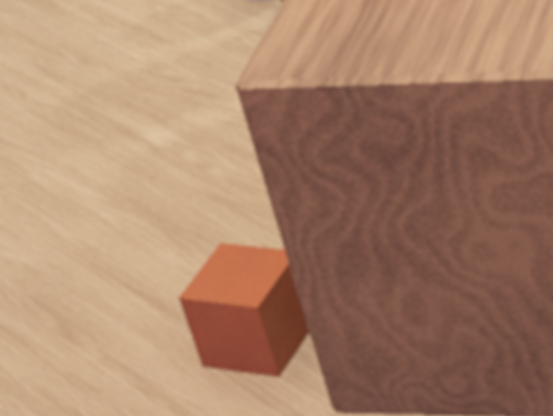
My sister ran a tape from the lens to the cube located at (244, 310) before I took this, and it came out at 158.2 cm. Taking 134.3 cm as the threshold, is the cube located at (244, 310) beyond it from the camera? Yep.
